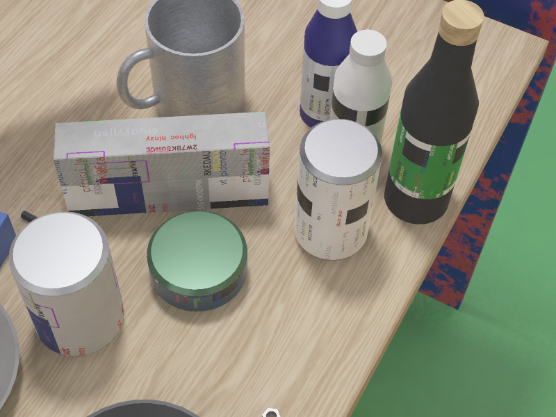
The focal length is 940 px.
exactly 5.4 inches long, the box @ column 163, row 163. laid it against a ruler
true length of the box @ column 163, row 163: 5.4 inches.
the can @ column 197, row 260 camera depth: 23.6 inches.
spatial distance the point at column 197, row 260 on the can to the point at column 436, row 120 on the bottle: 6.8 inches.
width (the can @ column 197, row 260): 2.5 inches.
